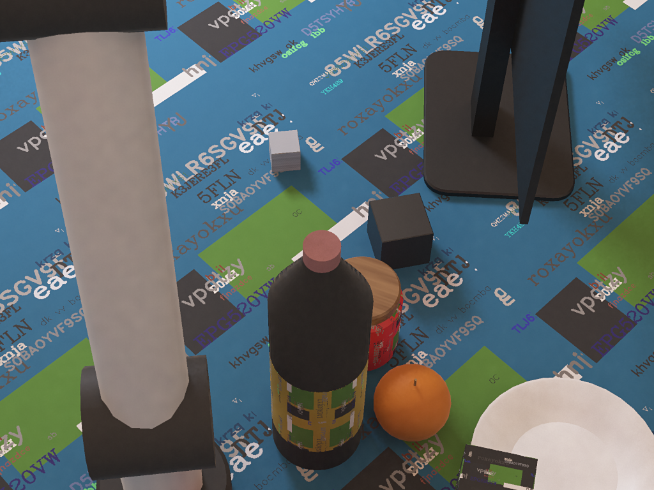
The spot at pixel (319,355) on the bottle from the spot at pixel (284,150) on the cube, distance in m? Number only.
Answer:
0.417
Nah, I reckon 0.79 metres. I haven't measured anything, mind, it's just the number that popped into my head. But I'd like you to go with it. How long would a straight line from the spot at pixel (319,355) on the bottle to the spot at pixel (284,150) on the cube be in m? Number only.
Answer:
0.417
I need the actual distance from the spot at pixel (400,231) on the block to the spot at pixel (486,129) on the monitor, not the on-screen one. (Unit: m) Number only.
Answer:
0.203
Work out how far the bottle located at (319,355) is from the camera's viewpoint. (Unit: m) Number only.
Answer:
1.012
